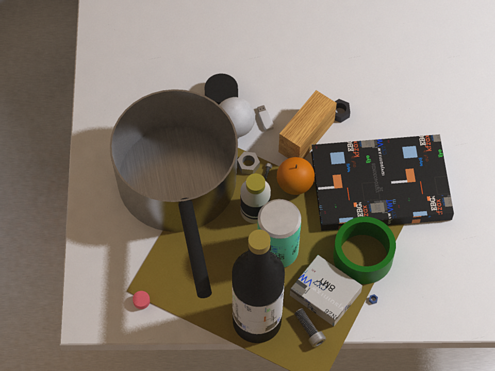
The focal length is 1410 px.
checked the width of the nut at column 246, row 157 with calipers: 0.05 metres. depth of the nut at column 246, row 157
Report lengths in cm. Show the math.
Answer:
True size = 5.0 cm (from the question)
Edges: (237, 162), (259, 164)
Apparent size = √((259 - 237)² + (164 - 162)²) = 22 px
Depth = focal length · true size / apparent size = 1410 · 5.0 / 22 = 320.5 cm
